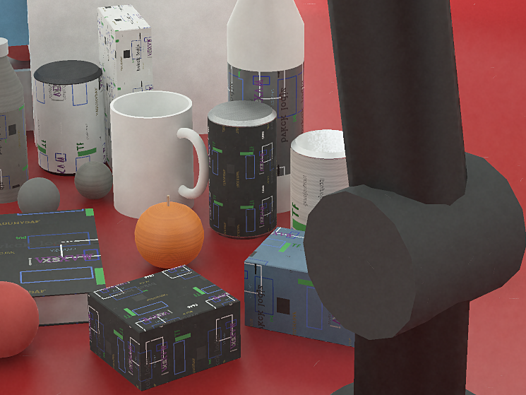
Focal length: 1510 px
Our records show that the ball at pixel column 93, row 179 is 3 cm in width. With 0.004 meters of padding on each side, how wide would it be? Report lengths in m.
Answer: 0.038 meters
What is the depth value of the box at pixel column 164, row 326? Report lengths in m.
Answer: 0.929 meters
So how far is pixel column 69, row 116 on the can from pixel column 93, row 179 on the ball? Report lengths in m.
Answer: 0.071 meters
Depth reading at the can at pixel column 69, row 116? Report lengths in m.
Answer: 1.25 meters
